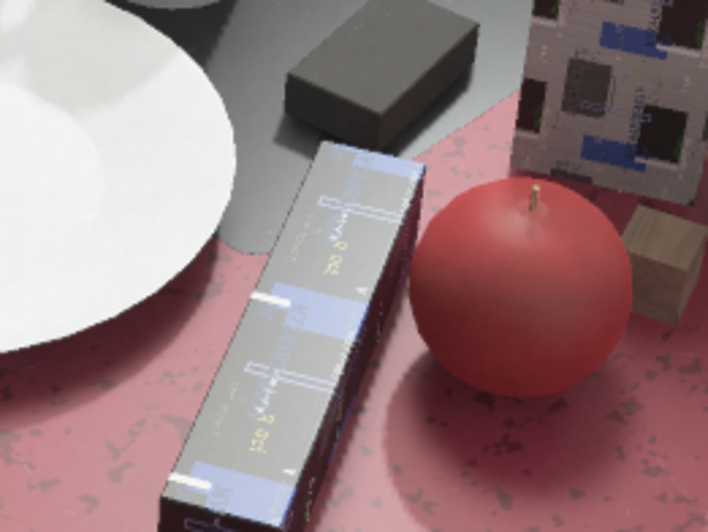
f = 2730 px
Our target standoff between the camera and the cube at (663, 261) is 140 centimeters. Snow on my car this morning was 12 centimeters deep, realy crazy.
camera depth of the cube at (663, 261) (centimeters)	105.3
